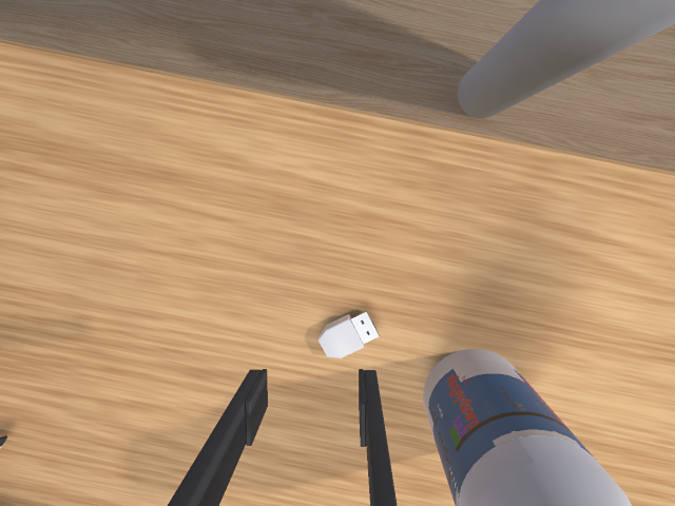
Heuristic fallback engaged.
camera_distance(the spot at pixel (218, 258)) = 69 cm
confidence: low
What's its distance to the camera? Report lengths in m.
0.218 m

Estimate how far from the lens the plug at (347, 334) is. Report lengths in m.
0.212 m

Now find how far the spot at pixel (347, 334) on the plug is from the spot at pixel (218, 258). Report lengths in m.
0.074 m

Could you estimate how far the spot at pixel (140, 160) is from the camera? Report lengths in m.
0.212 m

